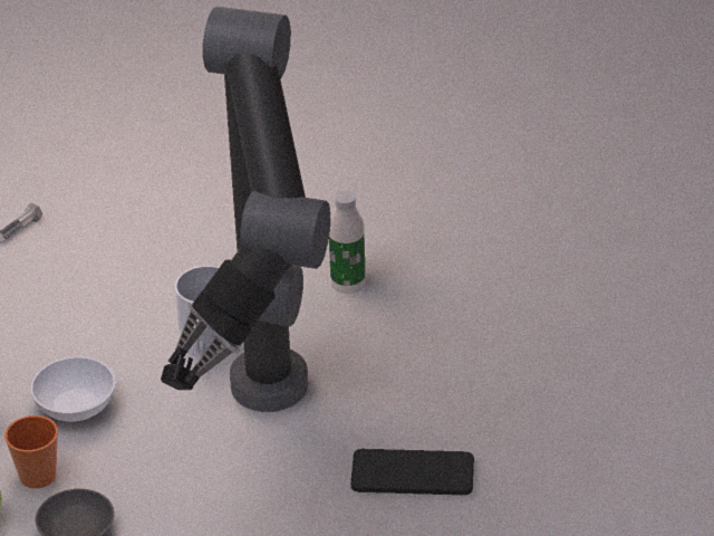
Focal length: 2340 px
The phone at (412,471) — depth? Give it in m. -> approx. 3.09 m
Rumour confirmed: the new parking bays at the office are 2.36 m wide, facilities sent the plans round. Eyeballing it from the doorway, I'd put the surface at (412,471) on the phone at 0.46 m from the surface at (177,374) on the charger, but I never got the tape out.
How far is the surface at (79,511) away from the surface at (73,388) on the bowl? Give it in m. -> approx. 0.24 m
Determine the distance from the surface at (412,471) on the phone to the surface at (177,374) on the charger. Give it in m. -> approx. 0.44 m
